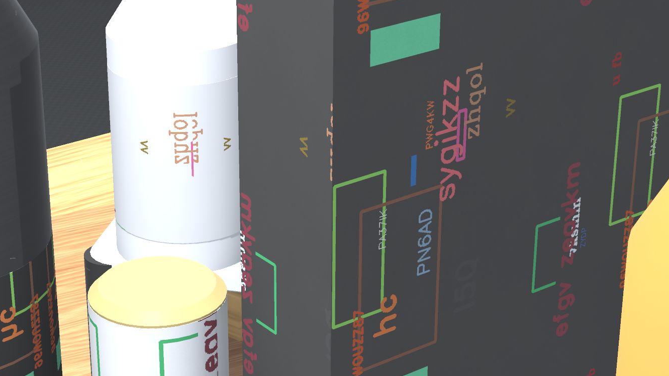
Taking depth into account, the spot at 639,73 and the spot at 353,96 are 14 cm apart.
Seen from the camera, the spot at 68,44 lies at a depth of 339 cm.
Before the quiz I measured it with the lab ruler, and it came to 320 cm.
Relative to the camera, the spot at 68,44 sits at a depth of 320 cm.
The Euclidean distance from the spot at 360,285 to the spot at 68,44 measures 271 cm.
